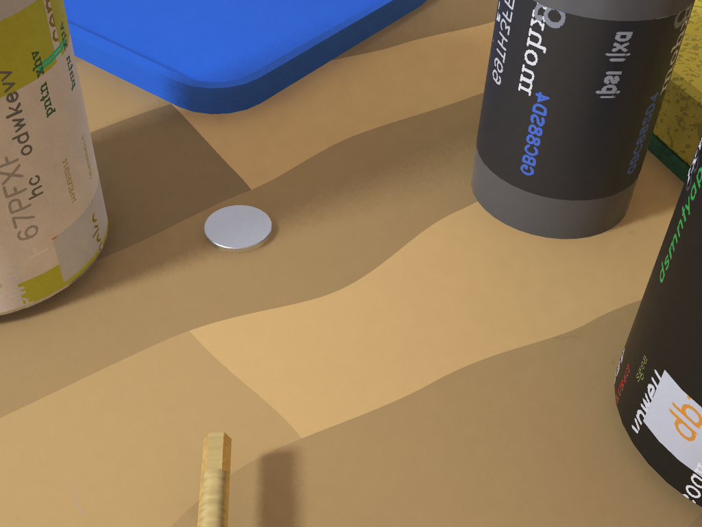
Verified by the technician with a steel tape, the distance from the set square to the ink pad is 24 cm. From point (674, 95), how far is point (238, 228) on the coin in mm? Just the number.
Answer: 148
